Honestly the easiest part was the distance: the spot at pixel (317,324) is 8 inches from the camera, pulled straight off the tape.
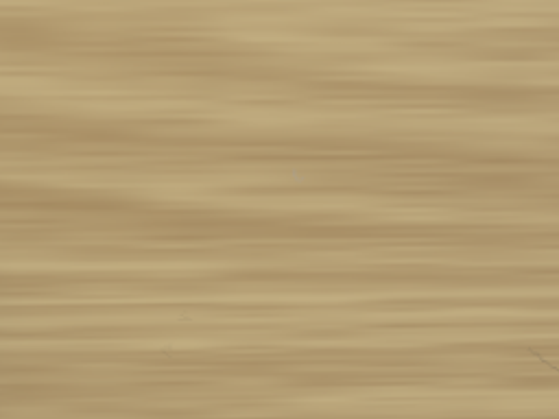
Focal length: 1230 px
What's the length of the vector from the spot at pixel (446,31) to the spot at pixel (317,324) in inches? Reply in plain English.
It comes to 2 inches.
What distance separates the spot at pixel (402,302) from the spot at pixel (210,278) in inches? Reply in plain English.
1.3 inches
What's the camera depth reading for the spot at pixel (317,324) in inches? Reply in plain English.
You said it's 8 inches.
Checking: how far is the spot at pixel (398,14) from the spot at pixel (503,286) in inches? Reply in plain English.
2 inches
